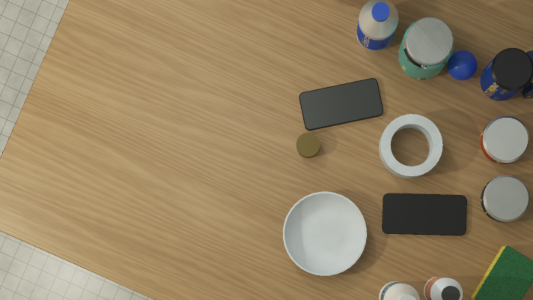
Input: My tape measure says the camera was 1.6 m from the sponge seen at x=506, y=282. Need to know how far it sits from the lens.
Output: The camera is 1.6 m from the sponge seen at x=506, y=282.
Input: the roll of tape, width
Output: 0.11 m wide.
